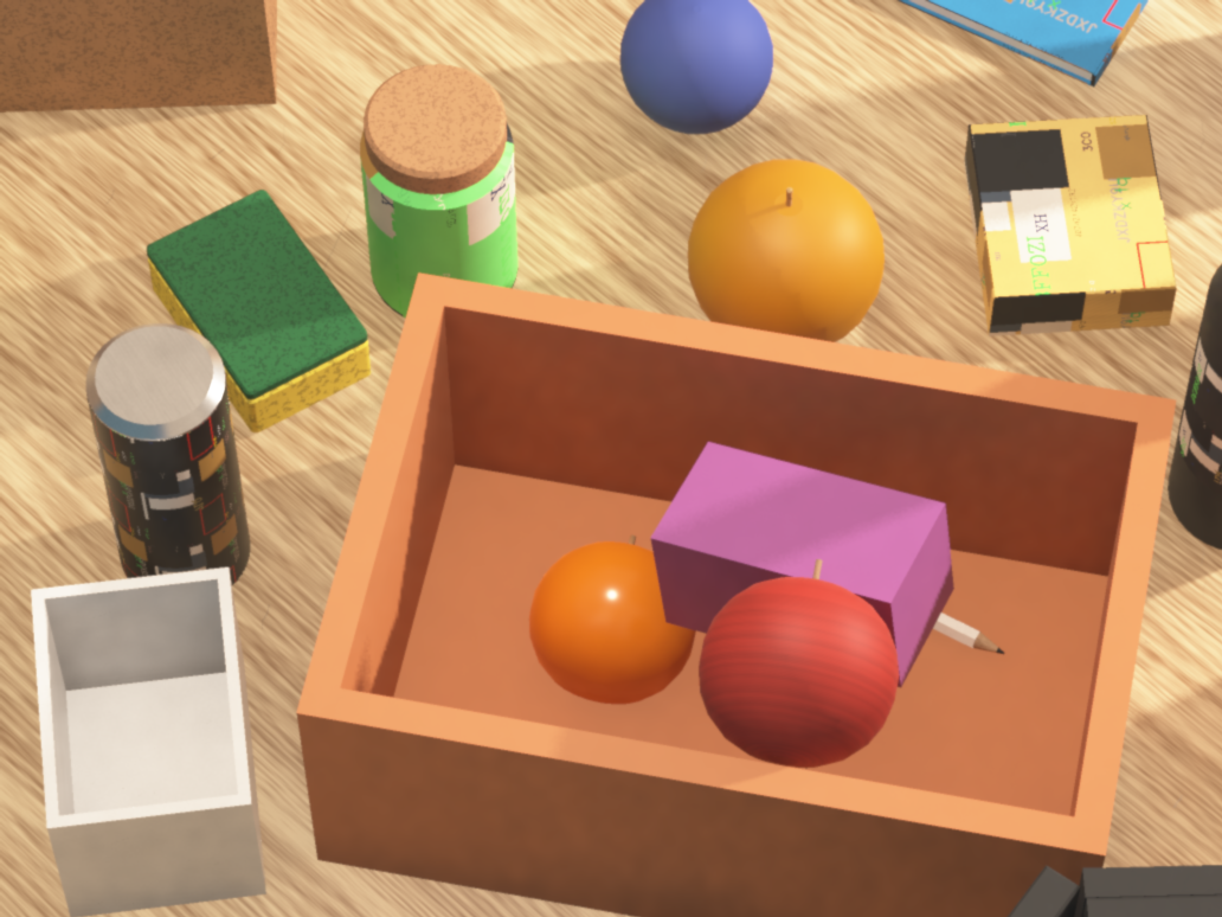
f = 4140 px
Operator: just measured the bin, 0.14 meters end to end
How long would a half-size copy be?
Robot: 0.07 meters
